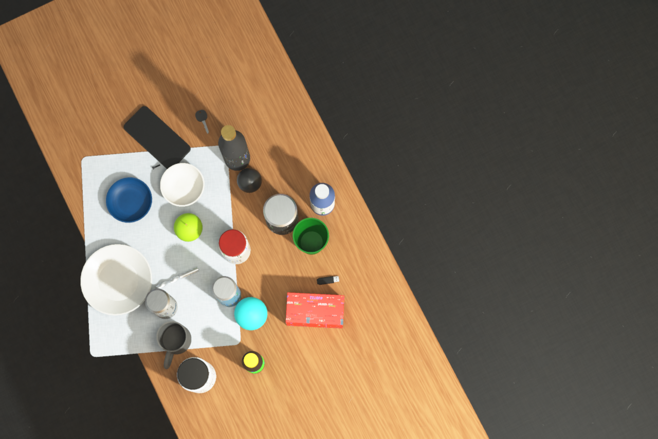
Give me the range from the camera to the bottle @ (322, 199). About 246 centimetres
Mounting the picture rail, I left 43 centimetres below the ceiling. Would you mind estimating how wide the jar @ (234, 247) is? About 6 centimetres
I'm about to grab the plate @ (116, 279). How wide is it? About 16 centimetres
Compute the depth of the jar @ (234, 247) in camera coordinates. About 245 centimetres
